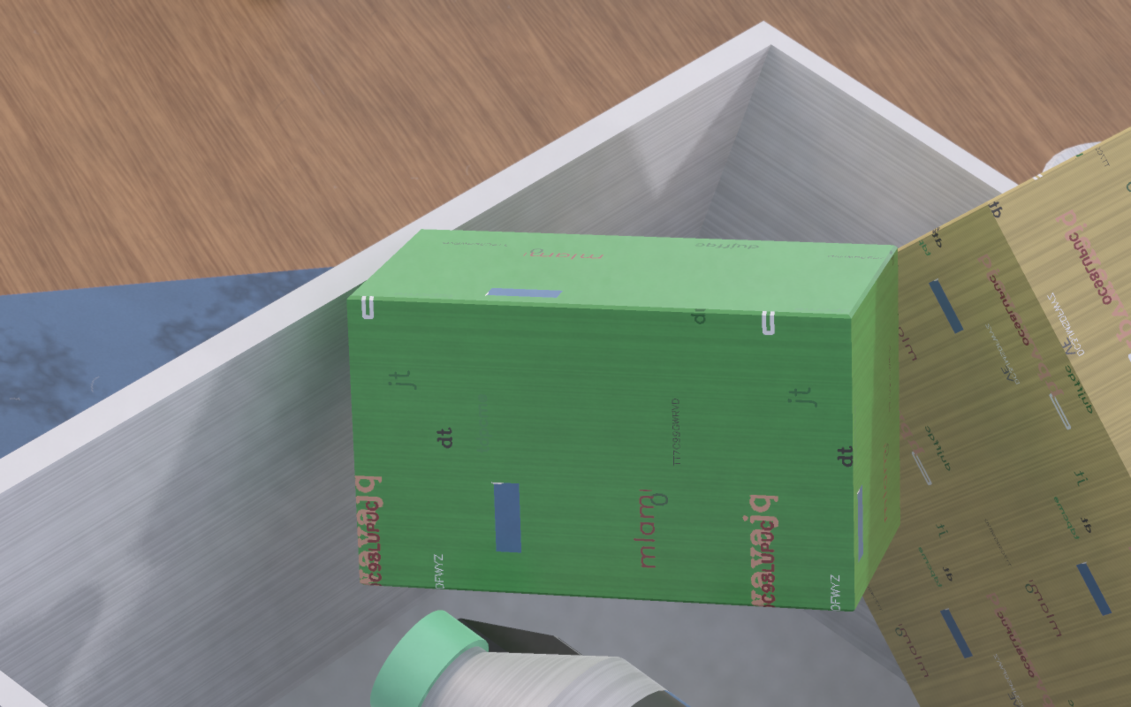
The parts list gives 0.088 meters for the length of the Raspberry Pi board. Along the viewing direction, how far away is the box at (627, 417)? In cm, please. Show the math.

True size ~ 14.1 cm
Edges: (351, 410), (899, 429)
Size in the image = sqrt((899 - 351)**2 + (429 - 410)**2) = 548 px
Focal length ~ 4330 px
Distance from the camera = focal length * true size / size in the image = 4330 * 14.1 / 548 = 111.4 cm
